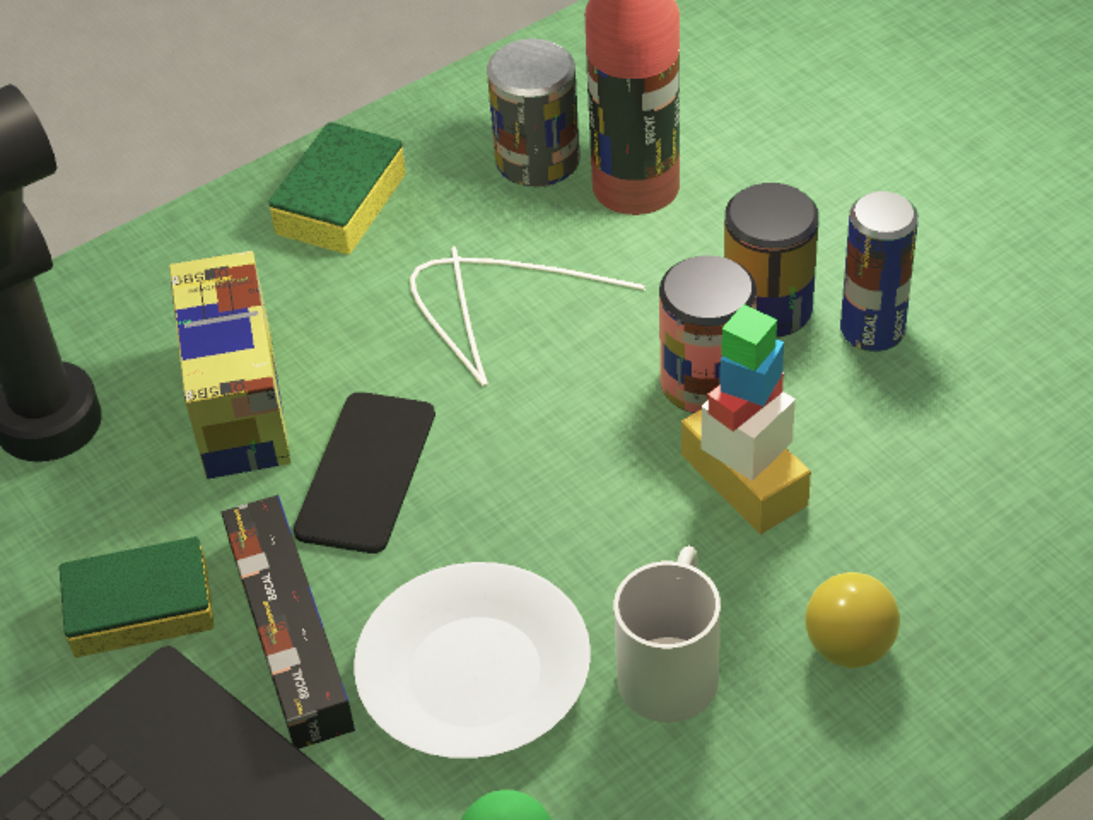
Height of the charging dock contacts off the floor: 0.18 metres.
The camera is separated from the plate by 1.47 metres.
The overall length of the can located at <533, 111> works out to 0.13 metres.
